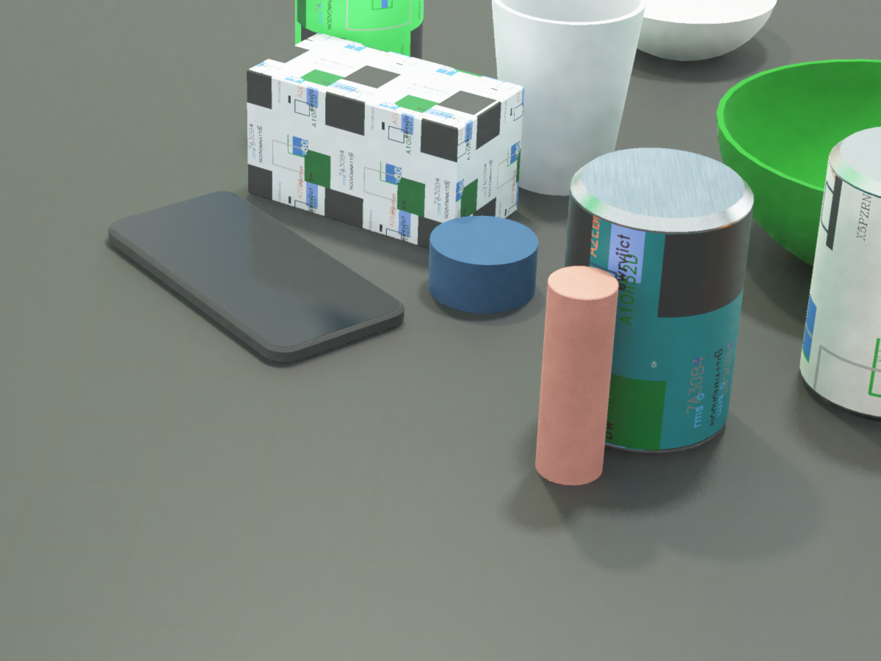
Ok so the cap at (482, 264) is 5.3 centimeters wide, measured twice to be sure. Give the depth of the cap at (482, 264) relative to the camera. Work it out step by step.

Real size ≈ 5.3 cm (as stated)
Edge pixels: (429, 262), (536, 266)
Size in the image = √((536 − 429)² + (266 − 262)²) = 107 px
Focal length ≈ 2040 px
Depth = focal length × real size / size in the image = 2040 × 5.3 / 107 = 101.0 cm
